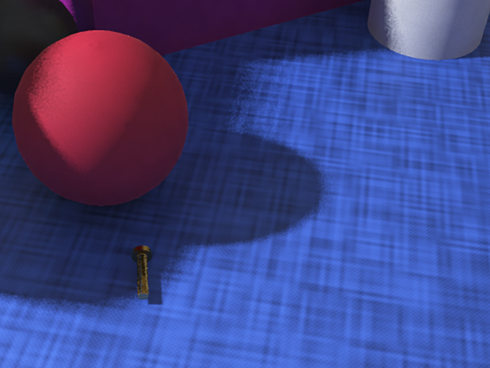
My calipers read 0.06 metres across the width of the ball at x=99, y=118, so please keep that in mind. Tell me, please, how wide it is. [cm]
6 cm
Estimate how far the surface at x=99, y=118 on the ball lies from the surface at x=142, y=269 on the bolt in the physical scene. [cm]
5.4 cm
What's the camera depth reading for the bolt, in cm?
25.8 cm
